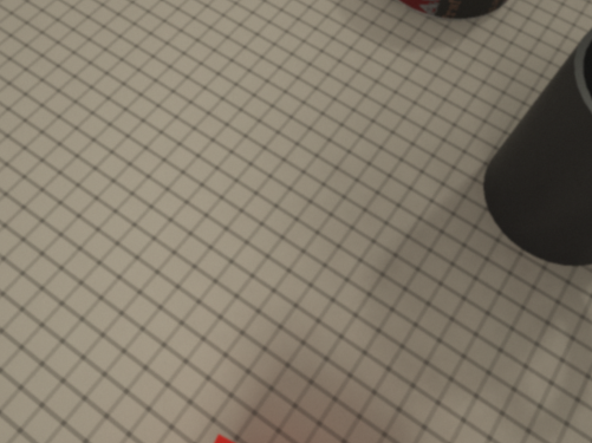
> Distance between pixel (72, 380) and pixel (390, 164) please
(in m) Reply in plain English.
About 0.176m.
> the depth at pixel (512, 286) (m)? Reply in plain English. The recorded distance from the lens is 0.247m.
That's 0.247m.
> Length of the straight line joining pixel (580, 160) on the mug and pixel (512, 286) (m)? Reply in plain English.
It comes to 0.068m.
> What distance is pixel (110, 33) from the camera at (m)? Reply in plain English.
The depth is 0.294m.
